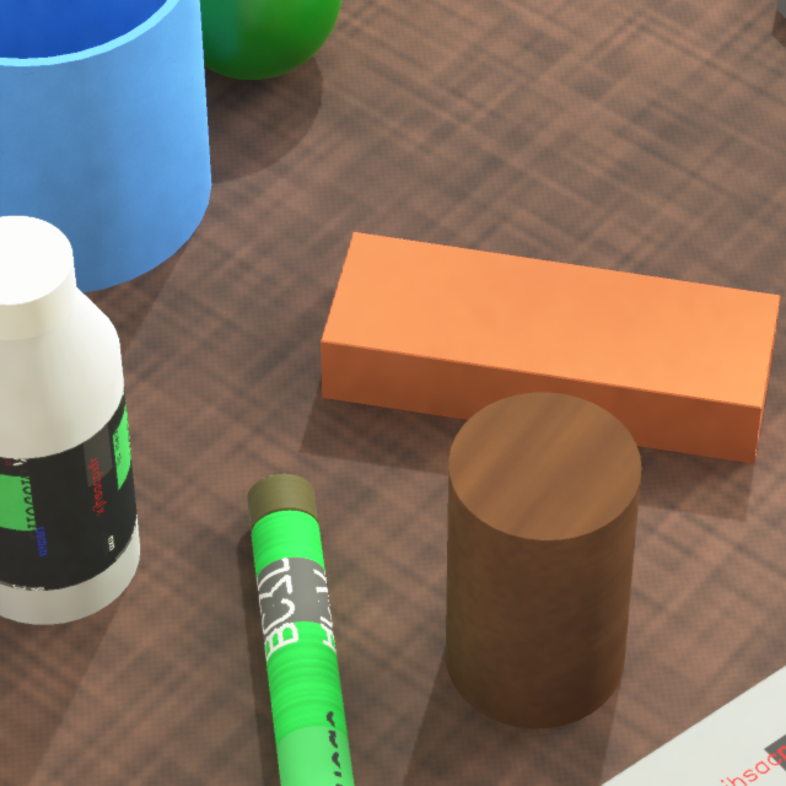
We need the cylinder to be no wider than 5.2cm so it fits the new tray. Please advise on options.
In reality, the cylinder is 4.7cm wide.
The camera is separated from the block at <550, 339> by 89.6cm.
